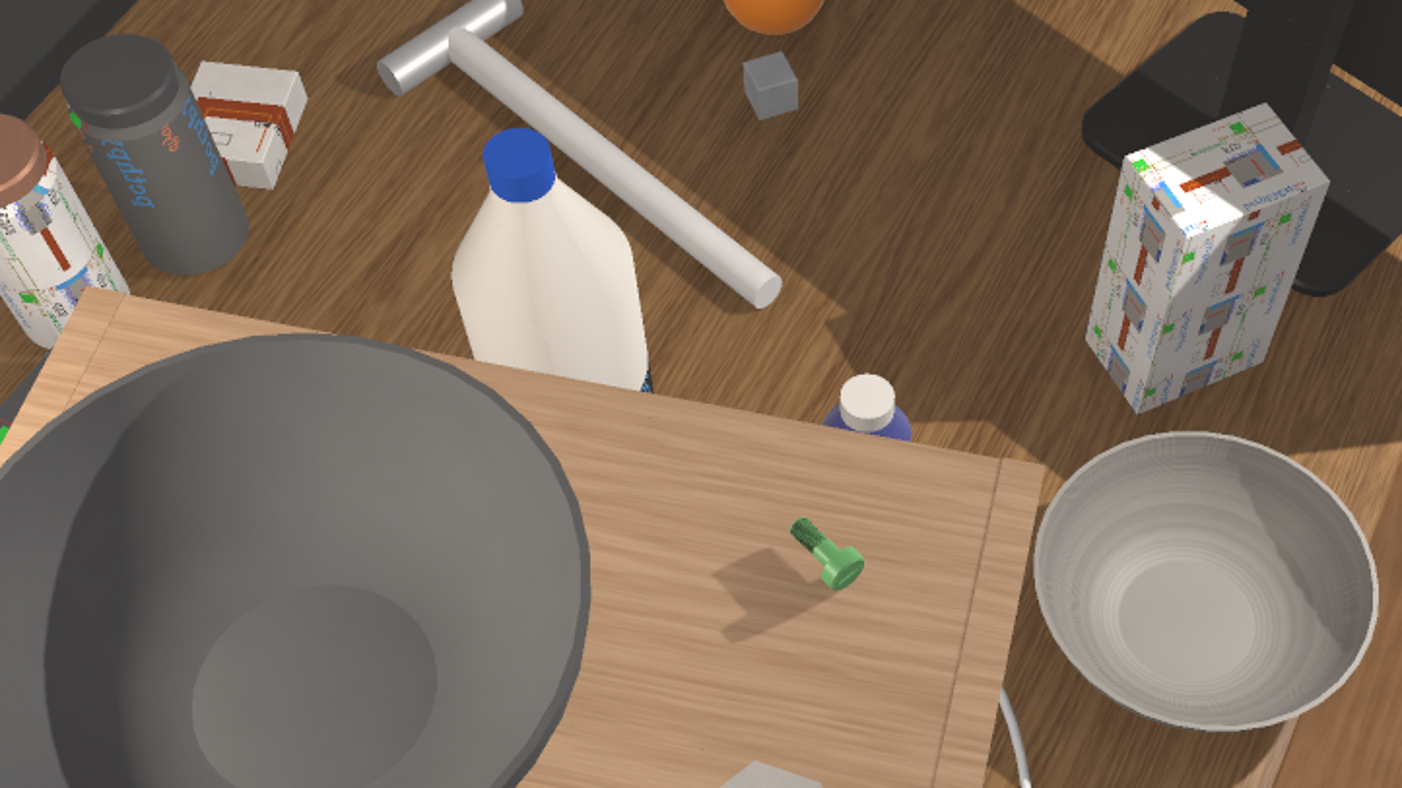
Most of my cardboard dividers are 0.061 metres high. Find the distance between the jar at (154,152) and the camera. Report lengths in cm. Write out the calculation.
Actual size ~ 6.9 cm
Edge pixels: (105, 180), (206, 126)
Apparent size = sqrt((206 - 105)**2 + (180 - 126)**2) = 115 px
Focal length ~ 1710 px
Depth = focal length * actual size / apparent size = 1710 * 6.9 / 115 = 102.6 cm
